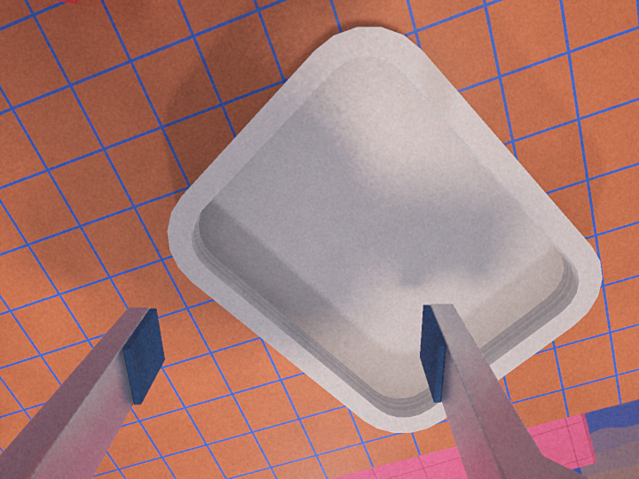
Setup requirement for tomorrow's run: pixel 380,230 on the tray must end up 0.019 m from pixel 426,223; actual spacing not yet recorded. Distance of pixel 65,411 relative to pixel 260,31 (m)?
Approximately 0.1 m.
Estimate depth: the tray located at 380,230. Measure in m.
Approximately 0.143 m.
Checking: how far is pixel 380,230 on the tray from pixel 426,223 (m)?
Approximately 0.014 m.
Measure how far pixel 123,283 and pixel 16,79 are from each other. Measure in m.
Approximately 0.066 m.
